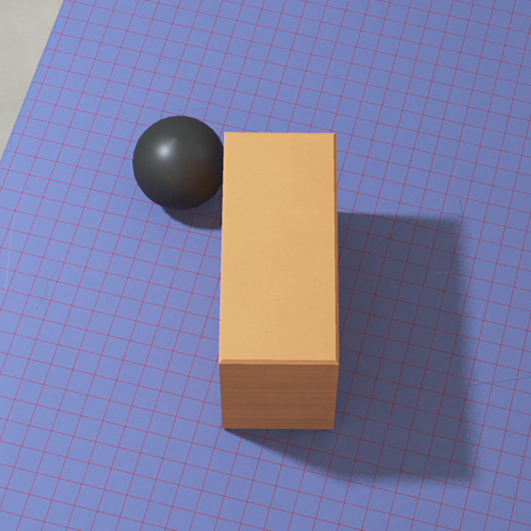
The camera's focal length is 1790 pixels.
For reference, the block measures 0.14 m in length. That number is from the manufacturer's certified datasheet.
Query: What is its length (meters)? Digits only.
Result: 0.14
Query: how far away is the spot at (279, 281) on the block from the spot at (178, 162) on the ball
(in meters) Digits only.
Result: 0.101
